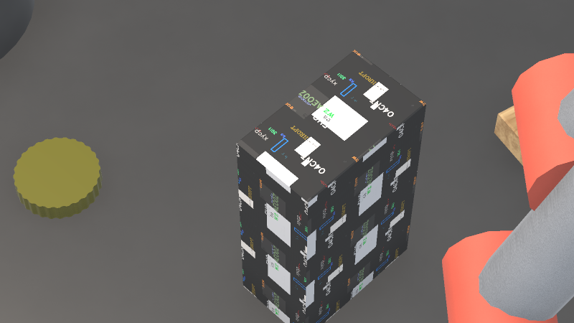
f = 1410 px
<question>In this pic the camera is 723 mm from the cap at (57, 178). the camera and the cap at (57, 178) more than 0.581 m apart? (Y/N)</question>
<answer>Y</answer>
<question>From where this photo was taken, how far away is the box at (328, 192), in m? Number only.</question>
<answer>0.591</answer>
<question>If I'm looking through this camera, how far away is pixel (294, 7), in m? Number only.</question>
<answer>0.803</answer>
